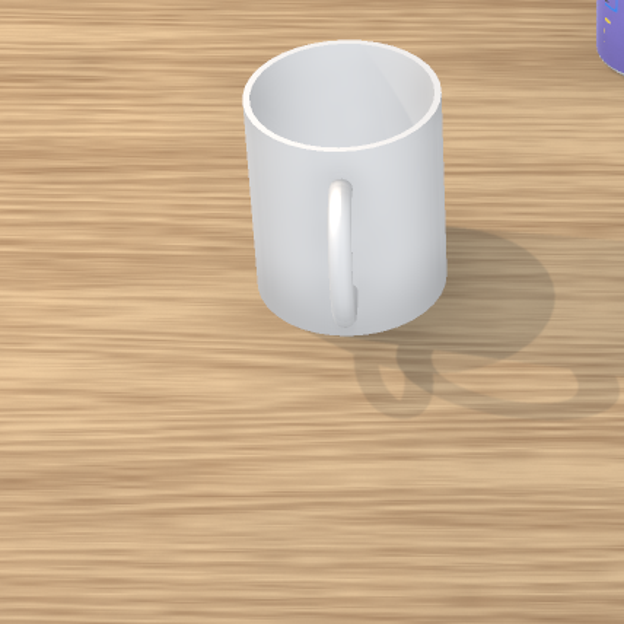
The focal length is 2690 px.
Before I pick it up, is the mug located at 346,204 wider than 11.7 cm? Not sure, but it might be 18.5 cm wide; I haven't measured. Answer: Nope.
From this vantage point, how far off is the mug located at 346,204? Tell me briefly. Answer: The depth of the mug located at 346,204 is 113.8 cm.
